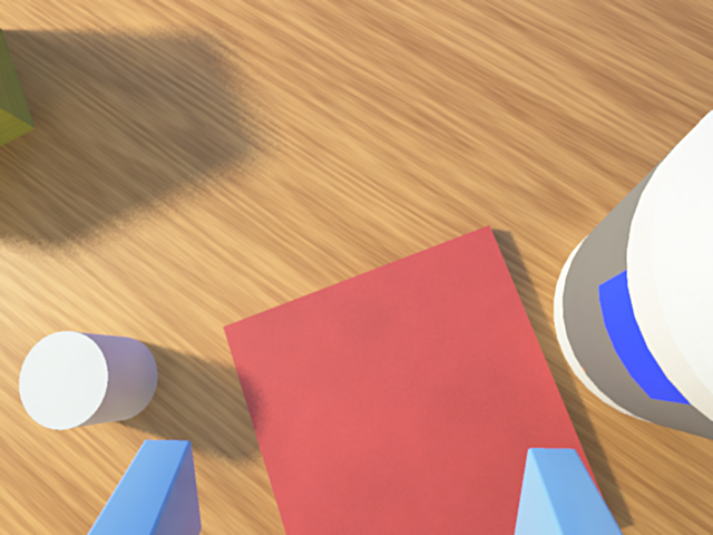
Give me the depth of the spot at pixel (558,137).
Approximately 19.2cm.
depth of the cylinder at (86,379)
17.2cm.
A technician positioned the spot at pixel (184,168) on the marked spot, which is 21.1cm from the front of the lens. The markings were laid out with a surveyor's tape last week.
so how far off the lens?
Depth: 21.1cm.
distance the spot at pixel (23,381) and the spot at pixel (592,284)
Straight line: 15.7cm.
